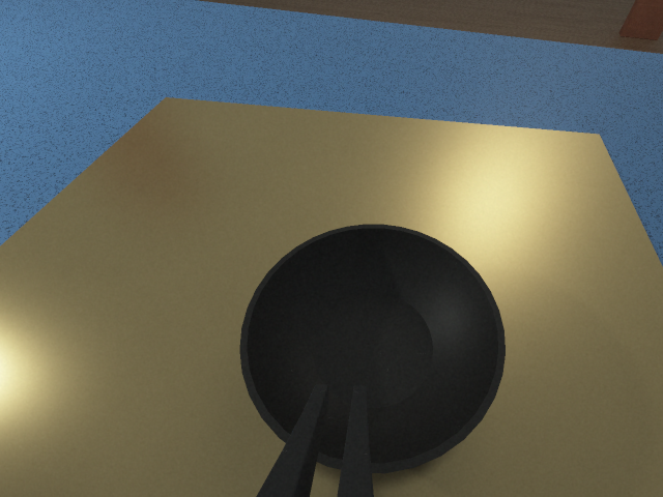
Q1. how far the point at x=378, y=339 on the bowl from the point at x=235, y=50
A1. 42.4 centimeters

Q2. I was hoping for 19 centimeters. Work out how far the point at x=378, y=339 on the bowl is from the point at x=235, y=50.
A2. 42.4 centimeters

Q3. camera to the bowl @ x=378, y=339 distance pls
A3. 17.2 centimeters

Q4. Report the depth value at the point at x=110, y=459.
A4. 15.8 centimeters

